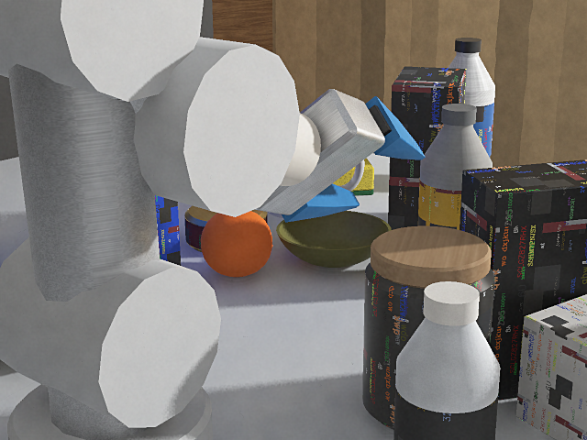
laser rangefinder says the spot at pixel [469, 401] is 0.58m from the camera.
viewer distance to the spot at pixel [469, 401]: 0.58m
